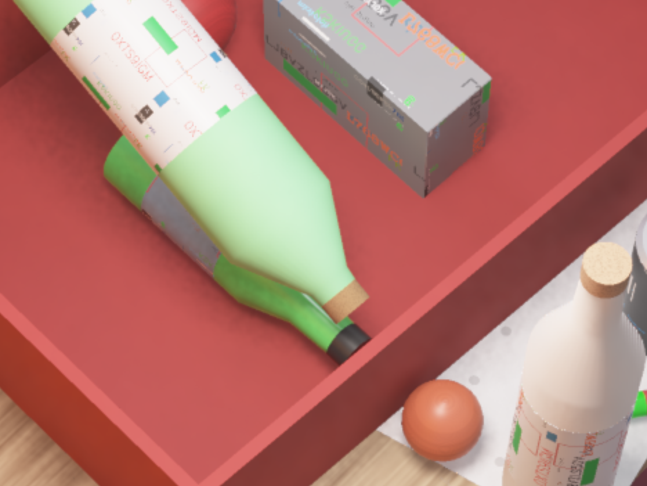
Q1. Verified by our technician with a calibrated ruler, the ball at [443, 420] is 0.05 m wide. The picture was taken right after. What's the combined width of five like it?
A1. Going by the figure you gave, it's 0.25 m.

